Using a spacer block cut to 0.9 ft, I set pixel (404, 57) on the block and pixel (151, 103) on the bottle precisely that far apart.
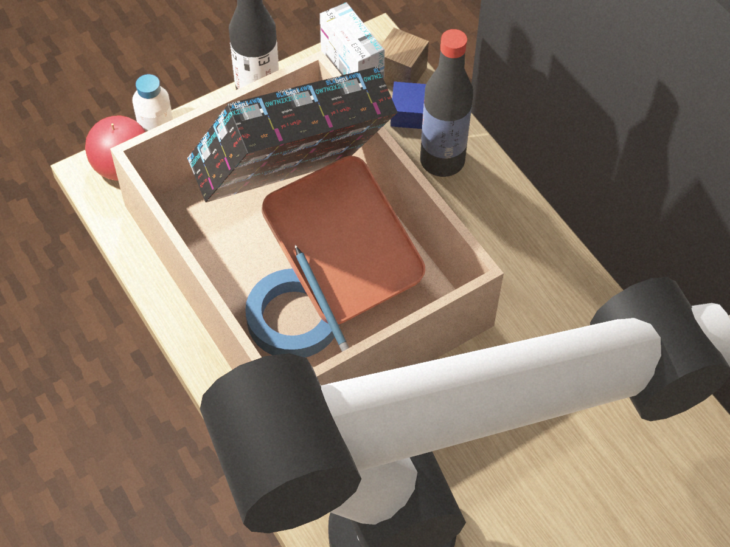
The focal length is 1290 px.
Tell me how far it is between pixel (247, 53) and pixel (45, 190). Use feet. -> ~3.4 ft
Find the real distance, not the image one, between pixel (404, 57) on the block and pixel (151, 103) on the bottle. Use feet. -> 0.9 ft
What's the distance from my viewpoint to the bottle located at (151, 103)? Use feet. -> ~4.3 ft
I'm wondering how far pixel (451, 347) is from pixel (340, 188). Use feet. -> ~0.6 ft
